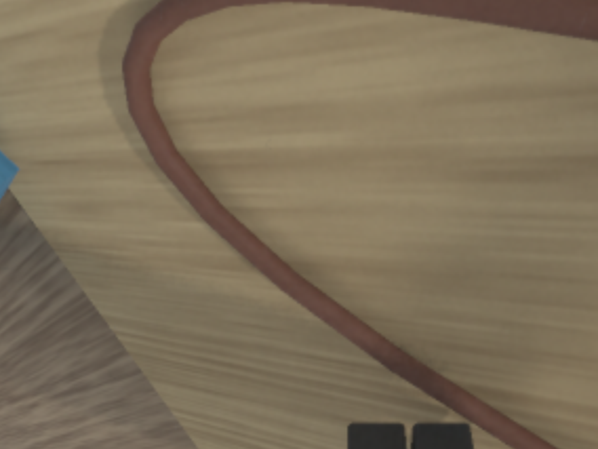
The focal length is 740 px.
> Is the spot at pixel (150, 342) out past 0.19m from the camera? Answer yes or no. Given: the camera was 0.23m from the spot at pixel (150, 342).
Yes.
